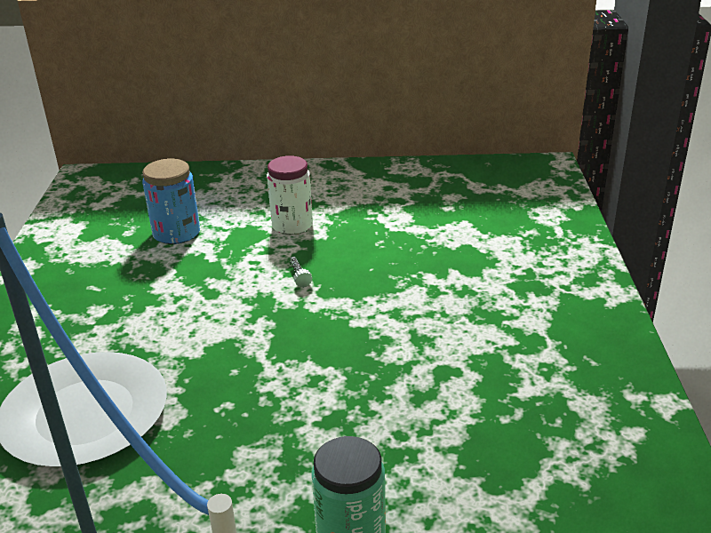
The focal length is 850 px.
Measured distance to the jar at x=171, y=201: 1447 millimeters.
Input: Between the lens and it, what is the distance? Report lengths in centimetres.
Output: 144.7 cm
